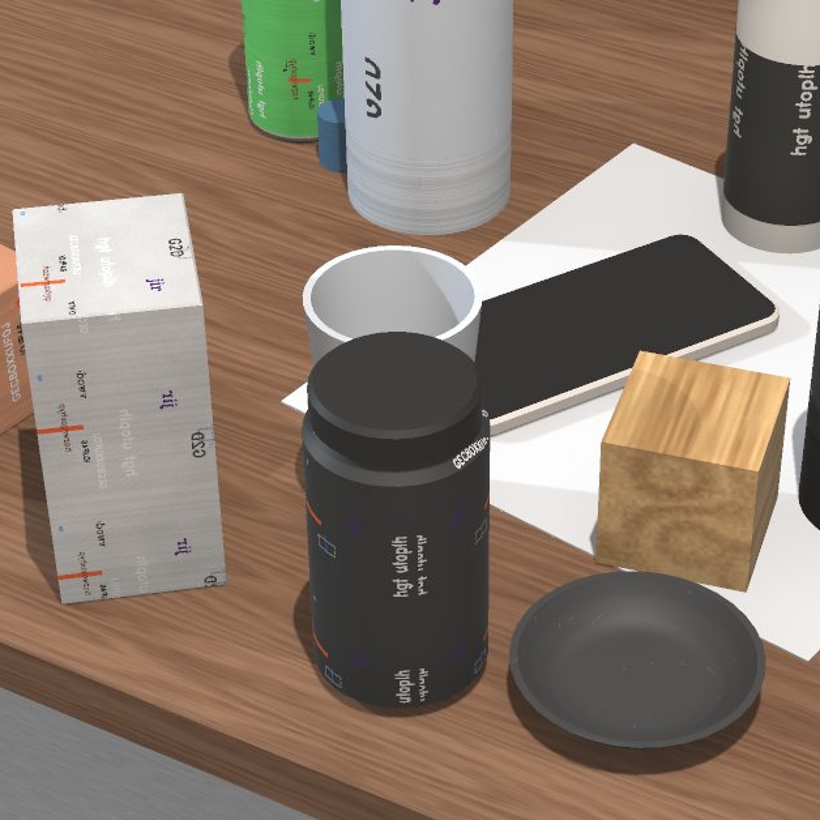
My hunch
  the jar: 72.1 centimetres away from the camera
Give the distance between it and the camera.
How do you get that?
Physical size ≈ 6.2 cm
Edge pixels: (307, 519), (488, 519)
Apparent size = 488 - 307 = 181 px
Focal length ≈ 2440 px
Distance from the camera = focal length · physical size / apparent size = 2440 · 6.2 / 181 = 83.6 cm
